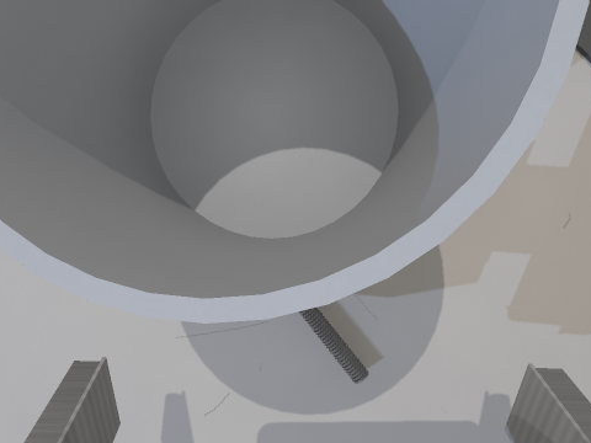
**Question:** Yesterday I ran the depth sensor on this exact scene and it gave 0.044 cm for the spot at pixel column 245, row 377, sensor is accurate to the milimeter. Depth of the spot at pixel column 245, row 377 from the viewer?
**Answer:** I think there's been a mix-up: it looks like 13.8 cm, not 0.044 cm.

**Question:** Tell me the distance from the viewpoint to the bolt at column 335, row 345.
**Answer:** ~13 cm

